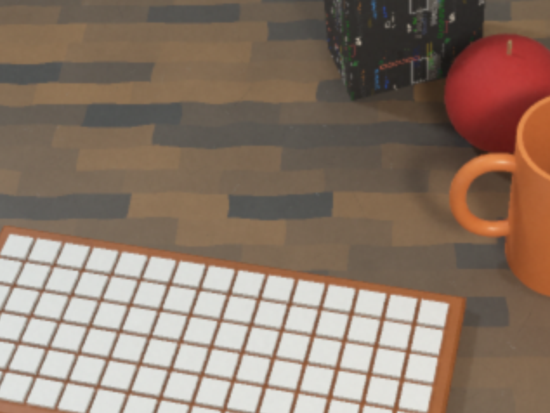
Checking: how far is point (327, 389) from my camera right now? 0.65 meters.
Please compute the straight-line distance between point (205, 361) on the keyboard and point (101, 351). 0.06 meters.
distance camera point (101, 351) 0.69 meters.
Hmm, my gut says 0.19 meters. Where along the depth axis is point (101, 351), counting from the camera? 0.69 meters.
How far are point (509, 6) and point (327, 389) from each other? 0.36 meters.
